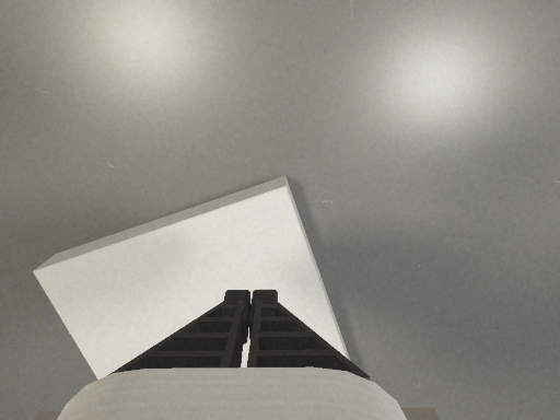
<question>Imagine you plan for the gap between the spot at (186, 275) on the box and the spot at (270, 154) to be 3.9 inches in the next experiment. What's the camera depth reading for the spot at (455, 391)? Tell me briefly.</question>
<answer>Estimated at 11.6 inches.</answer>
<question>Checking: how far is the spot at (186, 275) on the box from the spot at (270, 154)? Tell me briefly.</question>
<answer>Roughly 3.5 inches.</answer>
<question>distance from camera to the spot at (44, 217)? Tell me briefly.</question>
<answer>Roughly 10 inches.</answer>
